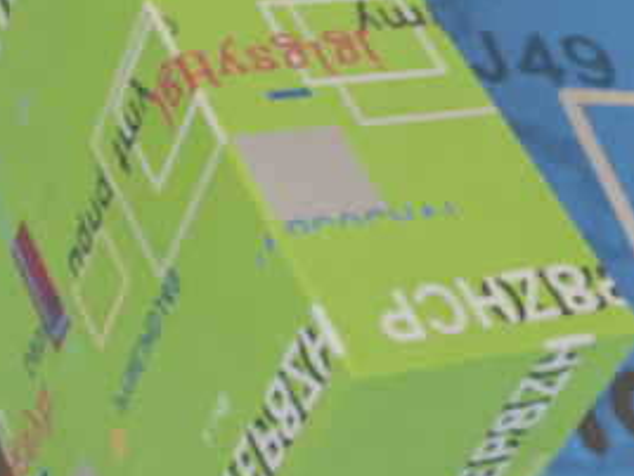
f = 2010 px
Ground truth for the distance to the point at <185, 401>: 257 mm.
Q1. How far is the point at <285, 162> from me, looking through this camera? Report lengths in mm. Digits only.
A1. 242

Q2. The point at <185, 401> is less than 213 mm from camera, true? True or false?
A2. false

